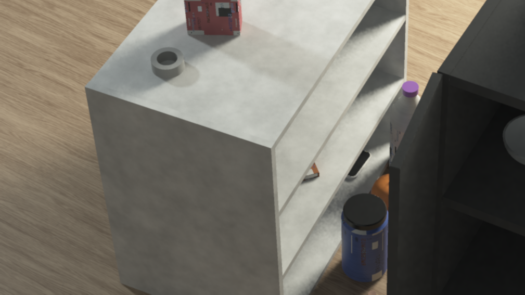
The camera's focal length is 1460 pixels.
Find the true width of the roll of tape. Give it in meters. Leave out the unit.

0.05

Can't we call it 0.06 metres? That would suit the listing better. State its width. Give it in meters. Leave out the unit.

0.05

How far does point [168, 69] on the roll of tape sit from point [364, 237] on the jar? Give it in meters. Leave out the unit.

0.48

